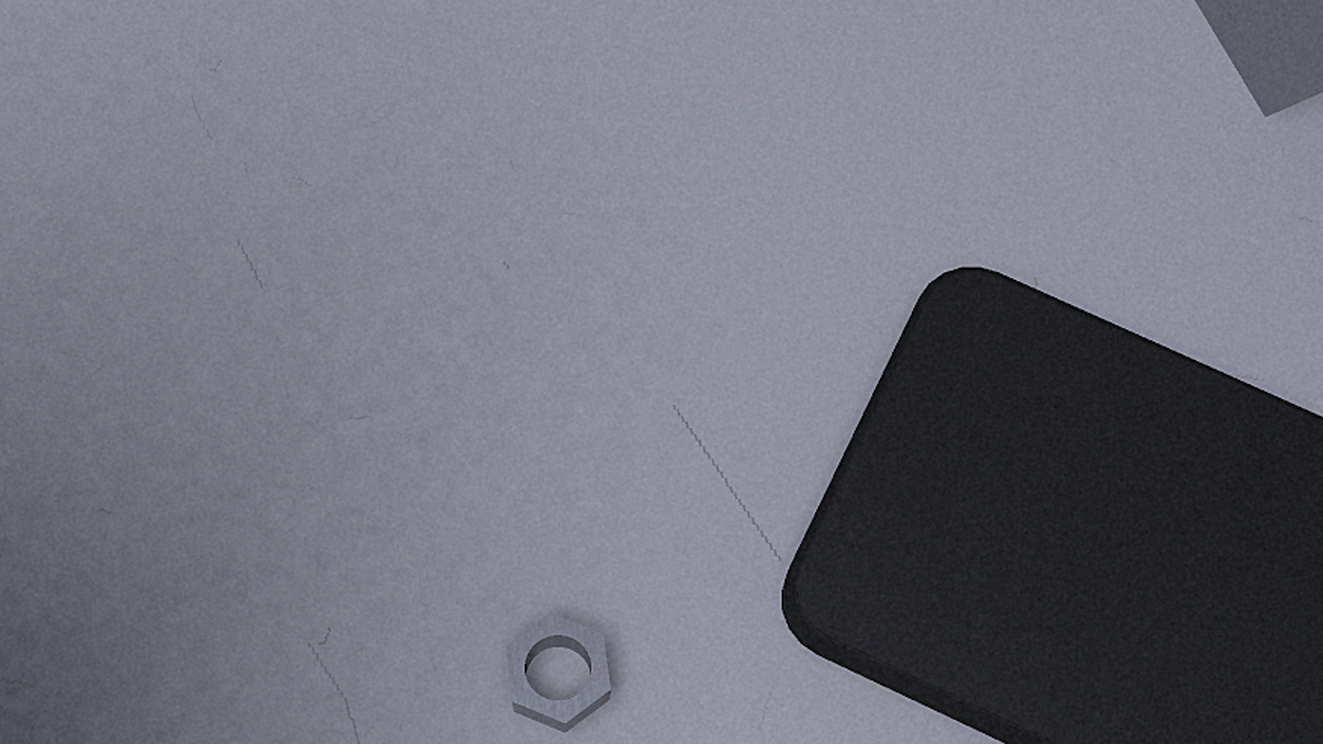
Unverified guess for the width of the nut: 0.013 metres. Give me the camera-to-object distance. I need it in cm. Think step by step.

Actual size ≈ 1.6 cm
Edges: (509, 678), (607, 666)
Size in pixels = √((607 - 509)² + (678 - 666)²) = 99 px
Focal length ≈ 2110 px
Distance = focal length · actual size / size in pixels = 2110 · 1.6 / 99 = 34.1 cm
